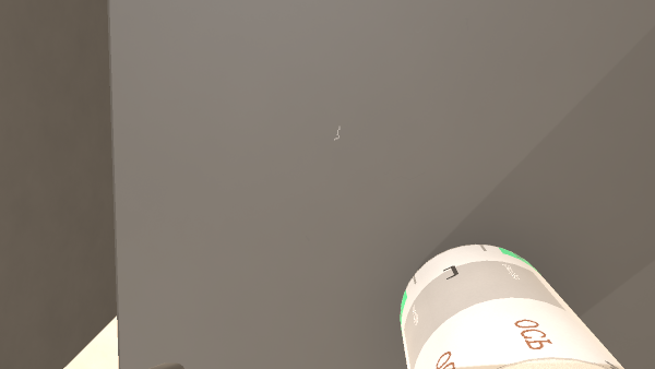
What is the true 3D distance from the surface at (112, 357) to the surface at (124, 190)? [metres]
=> 1.249
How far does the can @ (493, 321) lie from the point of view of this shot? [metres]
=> 0.176
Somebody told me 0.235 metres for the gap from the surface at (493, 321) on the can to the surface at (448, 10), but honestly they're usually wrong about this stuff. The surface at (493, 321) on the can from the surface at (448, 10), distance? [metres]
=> 0.136
